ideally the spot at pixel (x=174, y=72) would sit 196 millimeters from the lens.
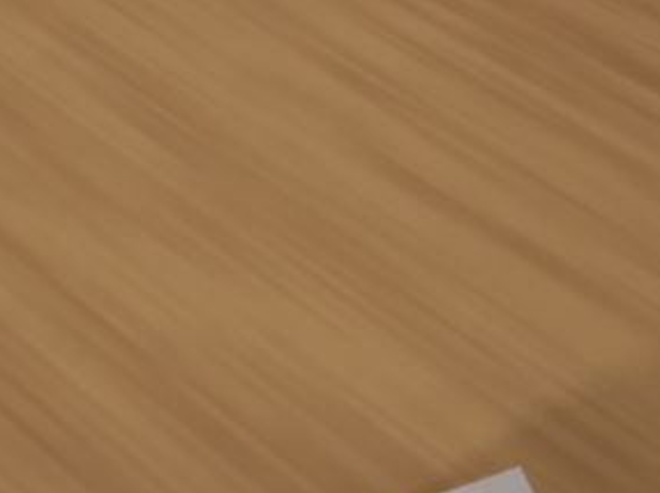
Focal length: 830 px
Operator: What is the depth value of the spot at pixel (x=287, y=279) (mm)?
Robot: 186
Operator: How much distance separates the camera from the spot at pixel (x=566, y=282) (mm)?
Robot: 192
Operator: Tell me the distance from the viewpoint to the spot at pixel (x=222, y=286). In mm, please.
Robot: 184
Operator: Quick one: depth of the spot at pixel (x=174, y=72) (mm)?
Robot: 213
